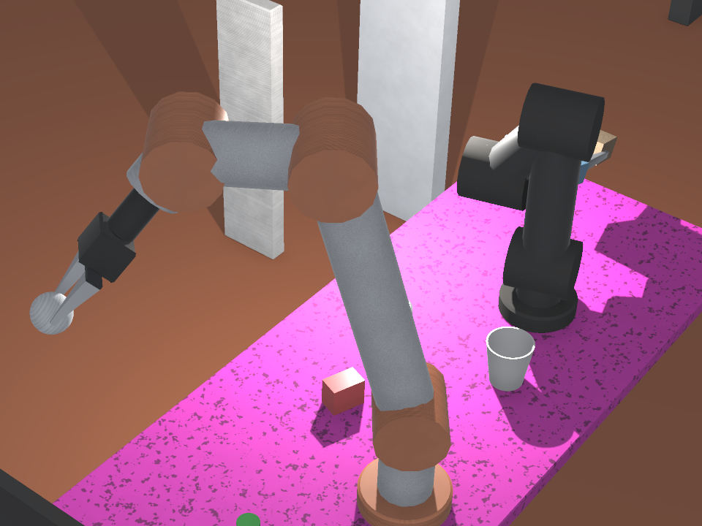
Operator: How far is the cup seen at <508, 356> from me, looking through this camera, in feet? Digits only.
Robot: 7.7
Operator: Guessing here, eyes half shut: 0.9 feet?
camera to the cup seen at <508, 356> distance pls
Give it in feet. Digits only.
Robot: 7.7
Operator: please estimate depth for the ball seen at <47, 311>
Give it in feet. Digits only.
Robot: 6.2
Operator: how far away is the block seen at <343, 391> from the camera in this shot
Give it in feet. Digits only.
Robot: 7.4
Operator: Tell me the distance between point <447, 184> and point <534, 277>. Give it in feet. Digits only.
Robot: 5
